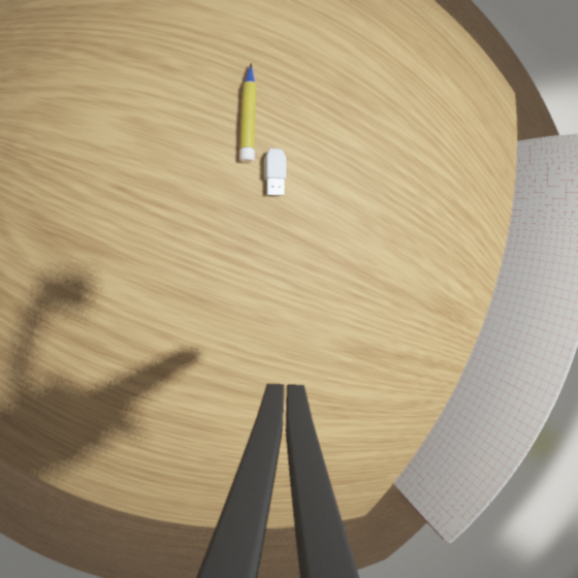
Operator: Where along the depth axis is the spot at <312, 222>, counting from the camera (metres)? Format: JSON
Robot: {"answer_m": 0.196}
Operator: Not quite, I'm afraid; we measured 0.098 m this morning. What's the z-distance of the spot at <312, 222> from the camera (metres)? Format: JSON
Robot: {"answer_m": 0.098}
